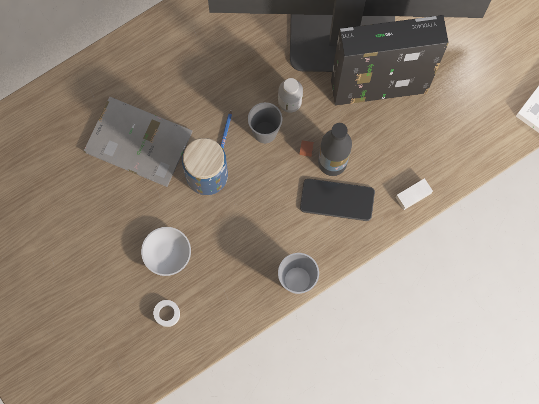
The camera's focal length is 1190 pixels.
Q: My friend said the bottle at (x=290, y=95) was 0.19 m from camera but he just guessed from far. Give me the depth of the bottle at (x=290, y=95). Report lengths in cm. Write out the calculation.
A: True size ≈ 4.8 cm
Opposite edges: (278, 95), (302, 95)
Size in the image = 302 - 278 = 24 px
Depth = focal length * true size / size in the image = 1190 * 4.8 / 24 = 238.0 cm
